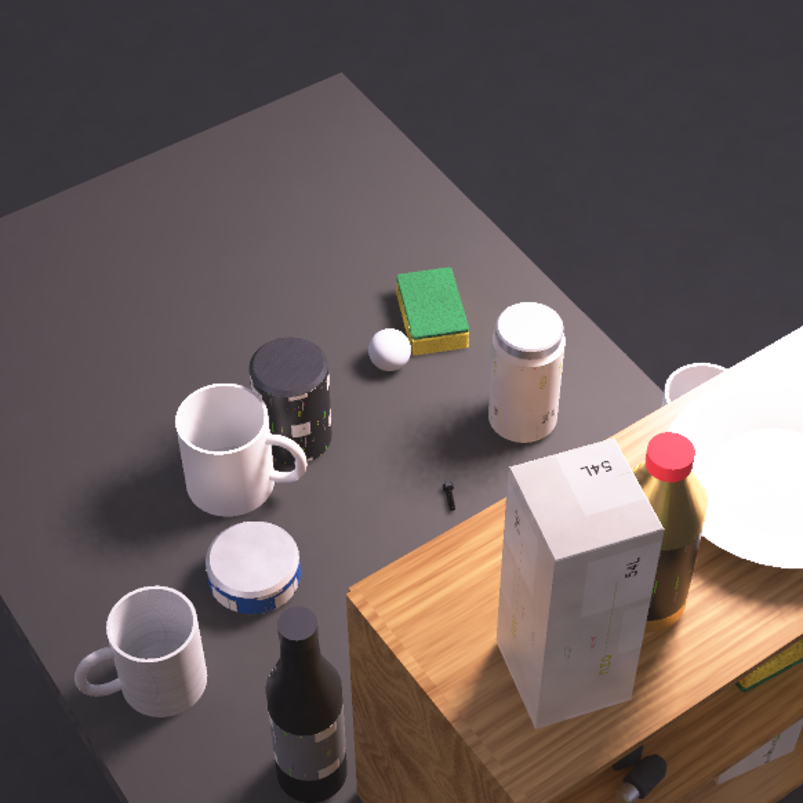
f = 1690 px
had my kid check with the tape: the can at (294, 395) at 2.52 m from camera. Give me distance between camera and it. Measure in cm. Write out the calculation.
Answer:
Distance = 252.0 cm (your figure)
No estimate is needed, so the answer is 252.0 cm.
